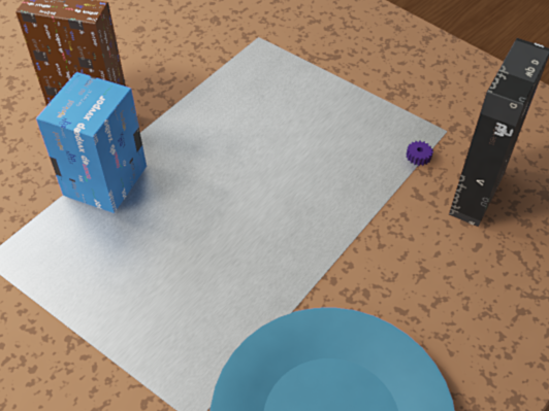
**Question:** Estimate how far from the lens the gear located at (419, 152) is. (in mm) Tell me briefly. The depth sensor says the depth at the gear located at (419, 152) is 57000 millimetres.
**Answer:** Roughly 841 millimetres. The 57000 millimetres figure must have the wrong number or unit.

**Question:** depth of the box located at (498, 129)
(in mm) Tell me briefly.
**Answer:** About 681 millimetres from the camera.

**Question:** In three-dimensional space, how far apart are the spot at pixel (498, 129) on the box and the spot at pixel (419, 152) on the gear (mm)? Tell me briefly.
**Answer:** 166 millimetres

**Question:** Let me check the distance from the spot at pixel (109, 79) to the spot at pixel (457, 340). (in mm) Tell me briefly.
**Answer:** It's about 461 millimetres.

